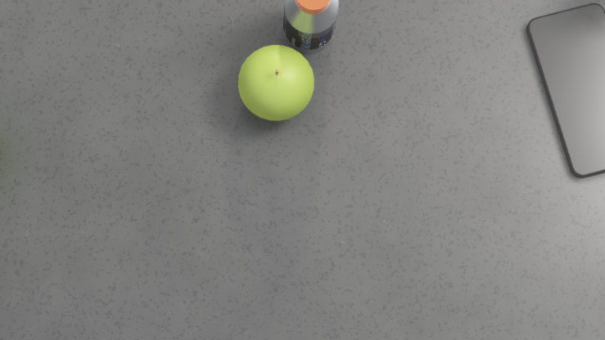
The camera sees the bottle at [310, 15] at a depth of 4.9 ft.
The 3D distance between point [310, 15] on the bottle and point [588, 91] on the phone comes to 0.9 ft.
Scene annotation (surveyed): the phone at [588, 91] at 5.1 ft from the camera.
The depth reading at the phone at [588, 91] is 5.1 ft.
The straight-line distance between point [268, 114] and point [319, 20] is 0.3 ft.
